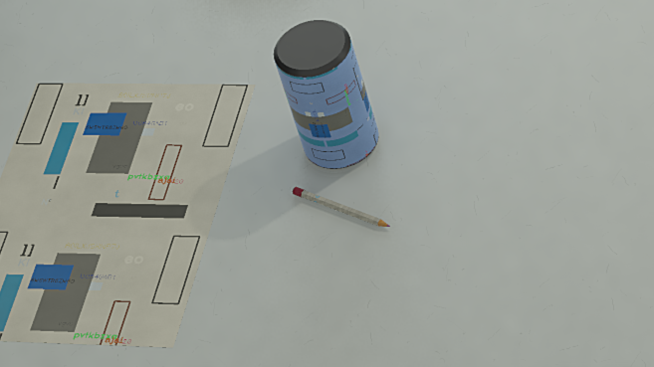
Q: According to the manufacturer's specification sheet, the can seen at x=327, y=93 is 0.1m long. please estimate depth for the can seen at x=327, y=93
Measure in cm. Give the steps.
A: True span = 10.0 cm (your figure)
Endpoints: (303, 22), (350, 165)
Span in pixels = sqrt((350 - 303)^2 + (165 - 22)^2) = 151 px
Focal length ≈ 3020 px
Depth = focal length * true span / span in pixels = 3020 * 10.0 / 151 = 200.0 cm
